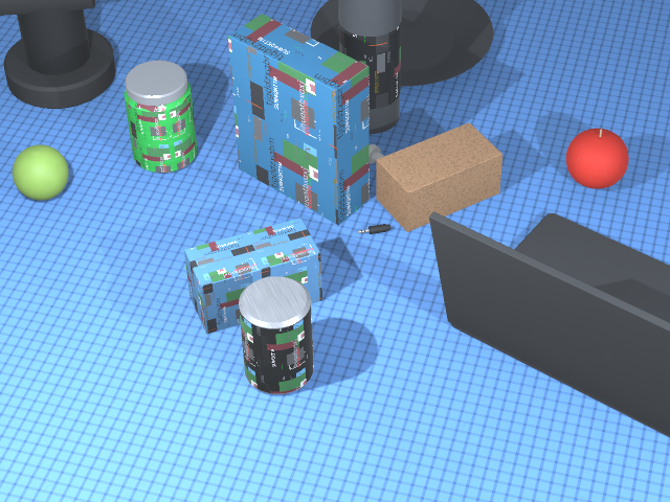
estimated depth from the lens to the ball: 1.7 m
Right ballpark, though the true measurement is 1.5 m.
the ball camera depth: 1.5 m
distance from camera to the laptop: 1.2 m
